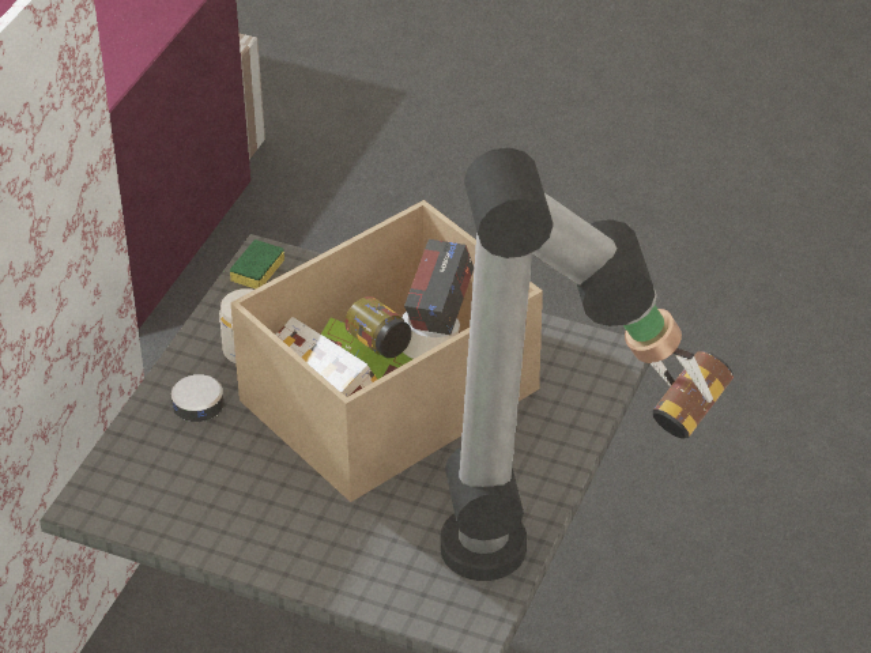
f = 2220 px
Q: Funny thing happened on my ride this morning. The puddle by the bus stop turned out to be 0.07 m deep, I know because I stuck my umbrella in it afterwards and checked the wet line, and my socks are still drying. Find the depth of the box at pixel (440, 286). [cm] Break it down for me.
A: Physical span ~ 14.7 cm
Edges: (424, 330), (454, 244)
Span in pixels = sqrt((454 - 424)**2 + (330 - 244)**2) = 91 px
Distance from the camera = focal length * physical span / span in pixels = 2220 * 14.7 / 91 = 358.6 cm
